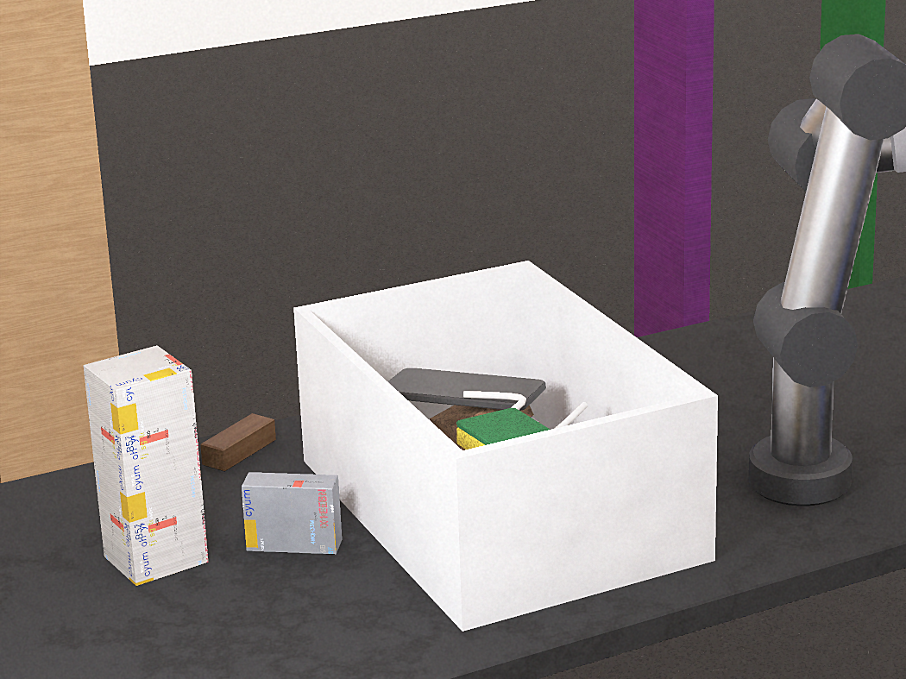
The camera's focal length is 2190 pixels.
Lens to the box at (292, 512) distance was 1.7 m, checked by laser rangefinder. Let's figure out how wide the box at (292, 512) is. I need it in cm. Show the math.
Distance from the camera = 170.0 cm (your figure)
Opposite edges: (243, 511), (340, 514)
Apparent size = sqrt((340 - 243)^2 + (514 - 511)^2) = 97 px
Physical size = distance from the camera * apparent size / focal length = 170.0 * 97 / 2190 = 7.5 cm
